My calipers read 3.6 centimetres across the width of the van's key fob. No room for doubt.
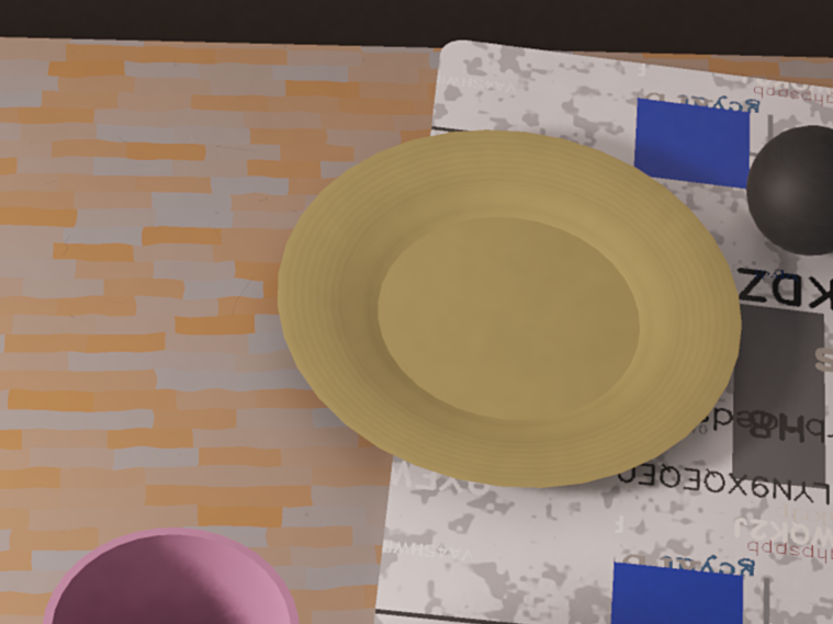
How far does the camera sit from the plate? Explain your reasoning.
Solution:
Real size ~ 19.2 cm
Edges: (280, 268), (737, 349)
Apparent size = sqrt((737 - 280)**2 + (349 - 268)**2) = 464 px
Focal length ~ 2840 px
Depth = focal length * real size / apparent size = 2840 * 19.2 / 464 = 117.5 cm
